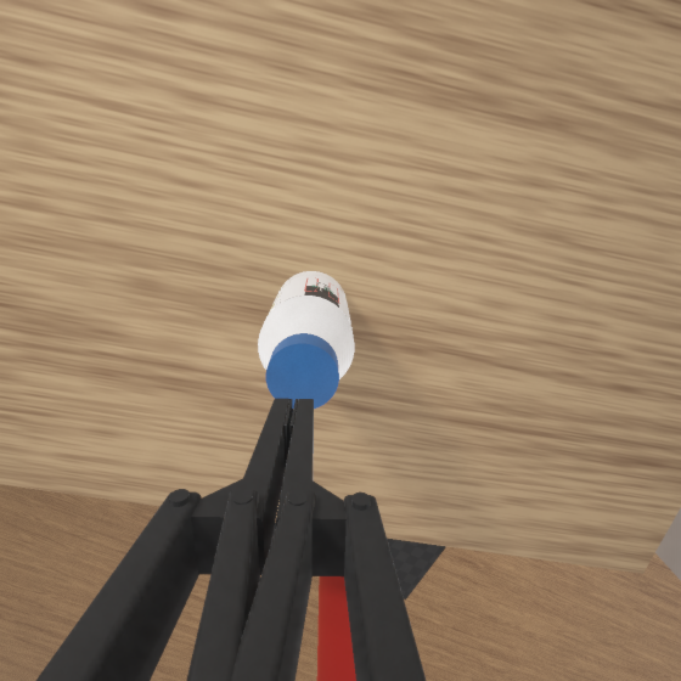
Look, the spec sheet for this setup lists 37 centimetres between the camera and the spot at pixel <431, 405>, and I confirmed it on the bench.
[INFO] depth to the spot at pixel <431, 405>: 37 centimetres
